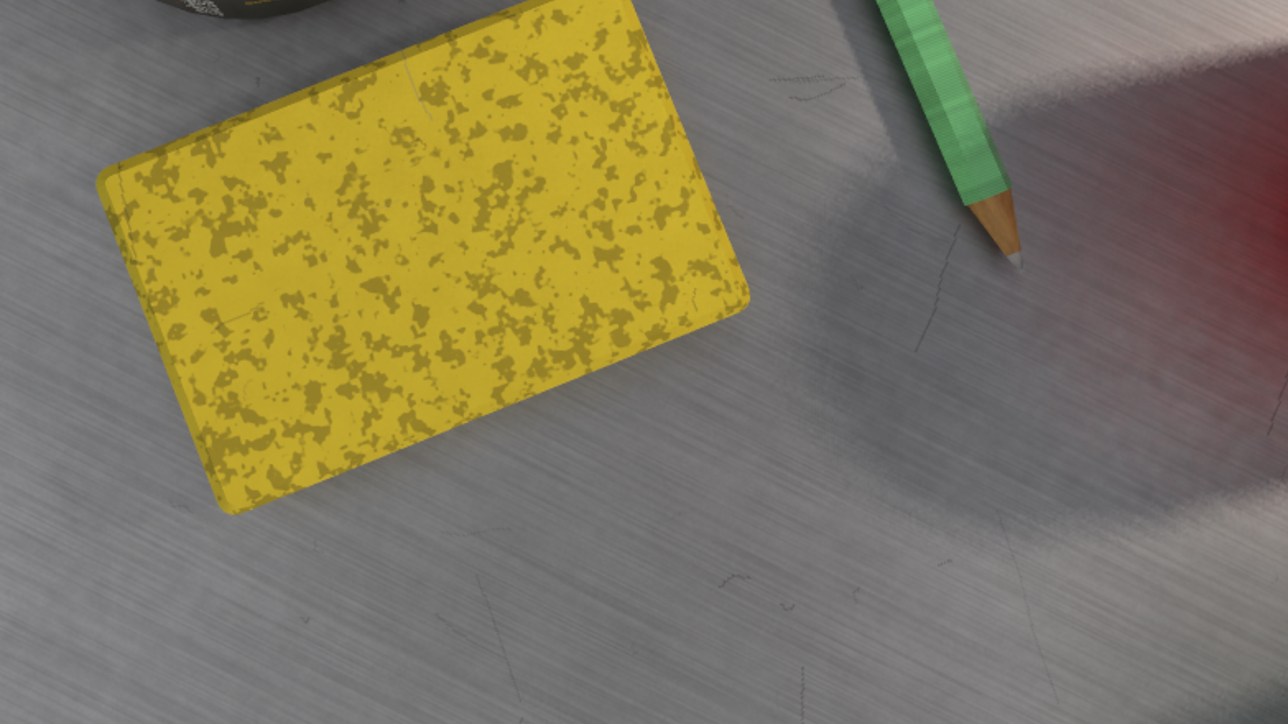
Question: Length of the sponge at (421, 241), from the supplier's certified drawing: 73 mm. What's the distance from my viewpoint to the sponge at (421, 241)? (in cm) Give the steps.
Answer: True span = 7.3 cm (from the question)
Edge pixels: (157, 347), (685, 135)
Span in the image = √((685 - 157)² + (347 - 135)²) = 569 px
Focal length ≈ 1800 px
Depth = focal length × true span / span in the image = 1800 × 7.3 / 569 = 23.1 cm
